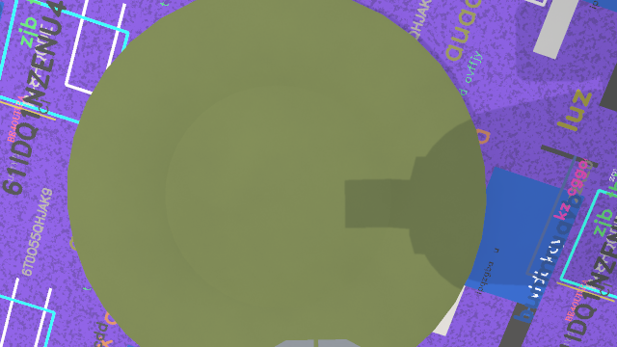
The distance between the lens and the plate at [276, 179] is 22.5 centimeters.
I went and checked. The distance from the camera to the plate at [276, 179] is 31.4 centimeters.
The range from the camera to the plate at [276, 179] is 31.4 centimeters.
